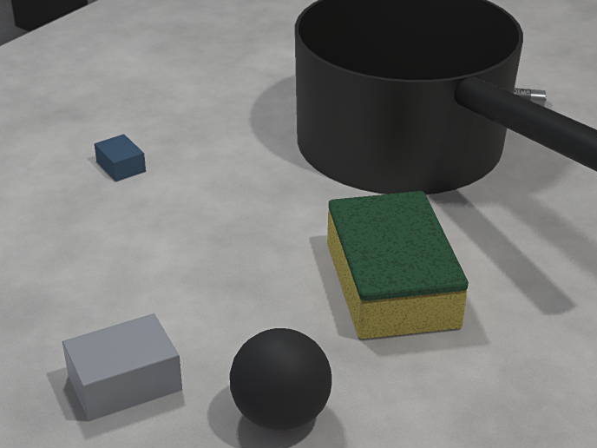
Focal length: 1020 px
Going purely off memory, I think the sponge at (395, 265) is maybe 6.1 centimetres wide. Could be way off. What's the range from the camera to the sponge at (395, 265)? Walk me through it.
True span ≈ 8.0 cm
Opposite edges: (336, 270), (456, 257)
Apparent span = √((456 − 336)² + (270 − 257)²) = 121 px
Depth = focal length × true span / apparent span = 1020 × 8.0 / 121 = 67.4 cm
